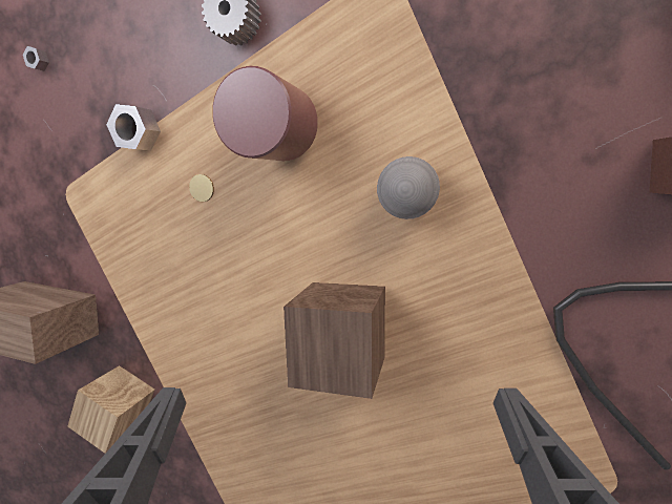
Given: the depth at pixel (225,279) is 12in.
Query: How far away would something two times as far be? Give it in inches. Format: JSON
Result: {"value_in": 24}
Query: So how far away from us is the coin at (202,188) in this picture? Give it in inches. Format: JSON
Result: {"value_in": 11.5}
